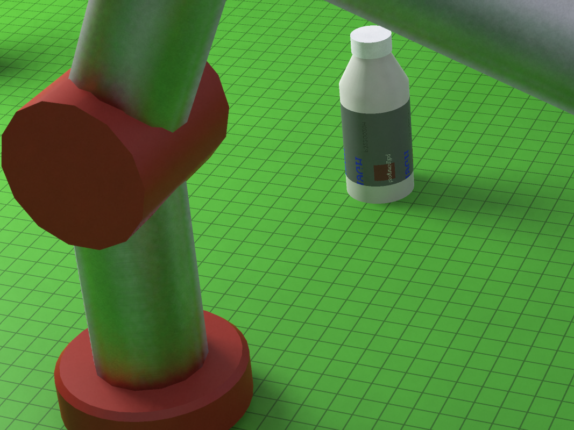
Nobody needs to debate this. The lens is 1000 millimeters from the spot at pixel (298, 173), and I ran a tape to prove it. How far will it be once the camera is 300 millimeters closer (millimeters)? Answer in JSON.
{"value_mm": 700}
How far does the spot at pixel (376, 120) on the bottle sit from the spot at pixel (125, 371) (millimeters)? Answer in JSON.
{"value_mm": 239}
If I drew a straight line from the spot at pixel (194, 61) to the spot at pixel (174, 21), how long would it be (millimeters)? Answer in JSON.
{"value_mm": 27}
